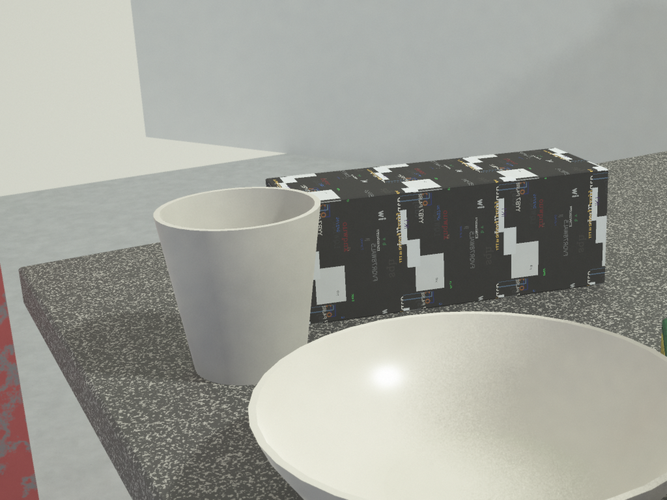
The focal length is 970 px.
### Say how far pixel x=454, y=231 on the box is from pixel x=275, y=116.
469.6 cm

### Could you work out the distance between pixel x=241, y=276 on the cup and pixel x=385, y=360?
8.1 cm

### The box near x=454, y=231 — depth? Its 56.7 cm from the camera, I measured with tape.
56.7 cm

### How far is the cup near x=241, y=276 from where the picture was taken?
46.2 cm

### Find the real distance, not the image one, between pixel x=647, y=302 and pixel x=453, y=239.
12 cm

